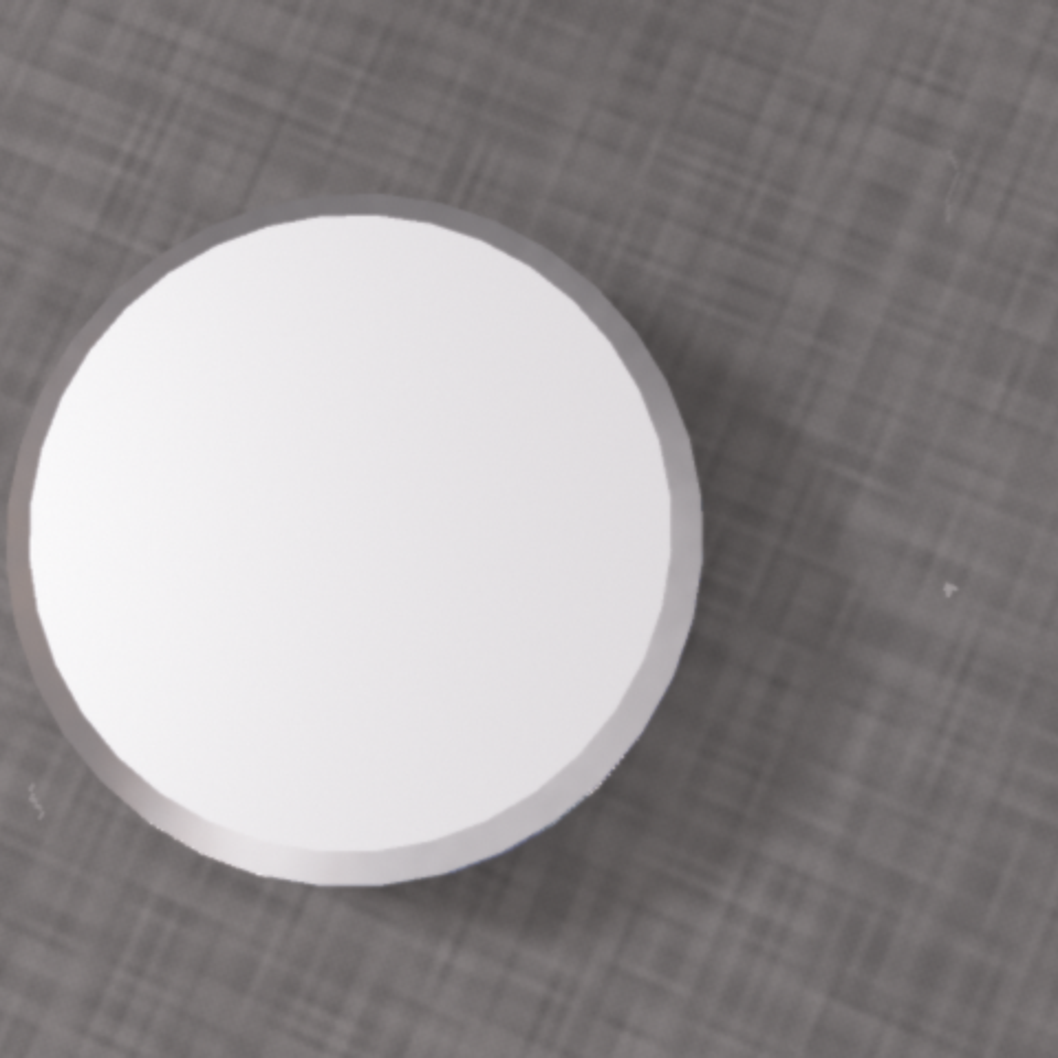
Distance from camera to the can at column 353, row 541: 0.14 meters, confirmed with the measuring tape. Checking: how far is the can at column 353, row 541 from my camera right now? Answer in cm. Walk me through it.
Distance from the camera = 14.0 cm (your figure)
There's nothing to calculate: the depth is 14.0 cm.
